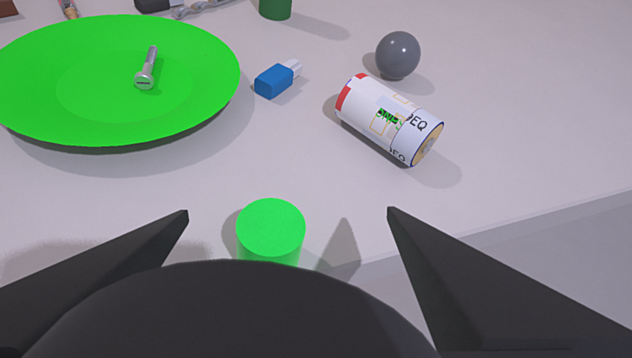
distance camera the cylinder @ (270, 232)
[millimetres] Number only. 141
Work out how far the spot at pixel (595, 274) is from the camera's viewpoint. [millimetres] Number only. 1105
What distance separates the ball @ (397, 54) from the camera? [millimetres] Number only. 260
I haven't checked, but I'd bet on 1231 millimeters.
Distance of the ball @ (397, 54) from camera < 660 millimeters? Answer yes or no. yes
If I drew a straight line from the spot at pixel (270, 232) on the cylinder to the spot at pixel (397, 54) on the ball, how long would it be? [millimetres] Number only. 184
